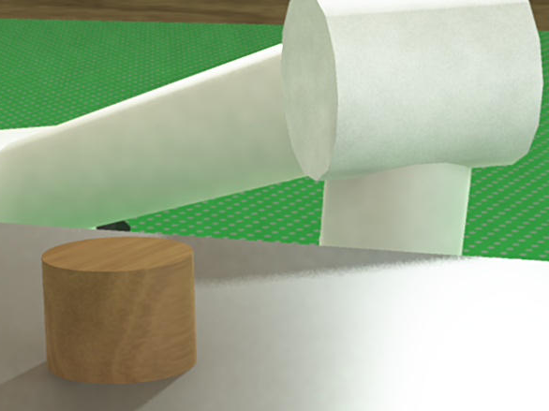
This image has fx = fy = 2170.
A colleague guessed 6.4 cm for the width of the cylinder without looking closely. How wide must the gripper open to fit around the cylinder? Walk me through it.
Distance from the camera ≈ 59.3 cm
Edges: (44, 312), (194, 307)
Apparent size = √((194 − 44)² + (312 − 307)²) = 150 px
Physical size = distance from the camera × apparent size / focal length = 59.3 × 150 / 2170 = 4.1 cm
